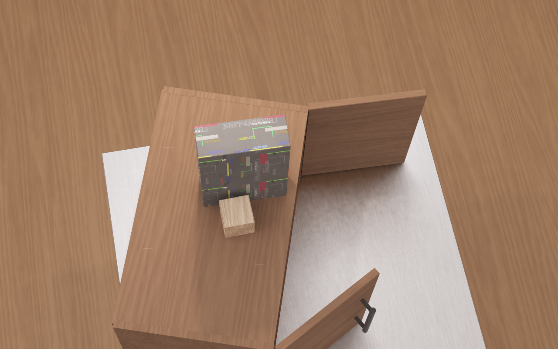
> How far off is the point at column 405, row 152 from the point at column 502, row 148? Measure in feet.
3.4 feet
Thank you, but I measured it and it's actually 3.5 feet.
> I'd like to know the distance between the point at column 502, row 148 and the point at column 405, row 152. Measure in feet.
3.5 feet
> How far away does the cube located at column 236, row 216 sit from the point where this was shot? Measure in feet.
6 feet
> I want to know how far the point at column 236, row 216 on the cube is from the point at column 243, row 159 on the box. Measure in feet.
0.5 feet
